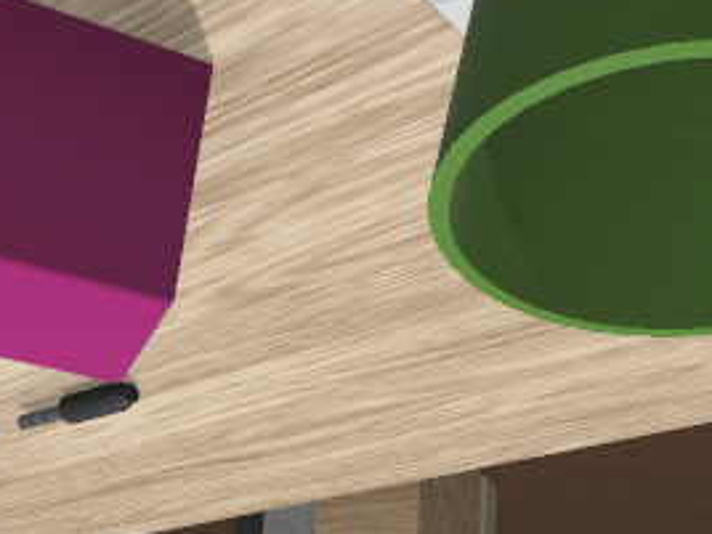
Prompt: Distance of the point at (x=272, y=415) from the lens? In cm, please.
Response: About 45.6 centimetres

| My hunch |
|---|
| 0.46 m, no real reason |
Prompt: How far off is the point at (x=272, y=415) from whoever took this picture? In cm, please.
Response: About 45.6 centimetres

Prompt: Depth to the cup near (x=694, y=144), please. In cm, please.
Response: About 20.3 centimetres

